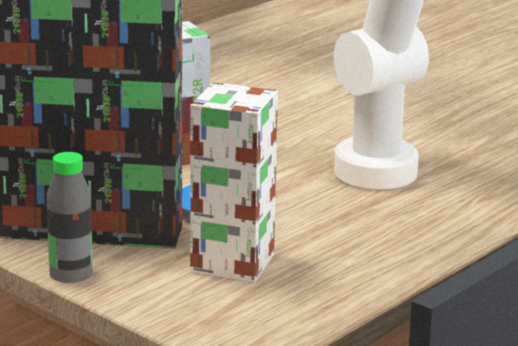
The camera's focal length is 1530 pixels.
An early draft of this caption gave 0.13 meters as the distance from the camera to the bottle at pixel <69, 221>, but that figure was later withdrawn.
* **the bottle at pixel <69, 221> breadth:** 0.05 meters
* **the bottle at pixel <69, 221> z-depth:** 1.6 meters
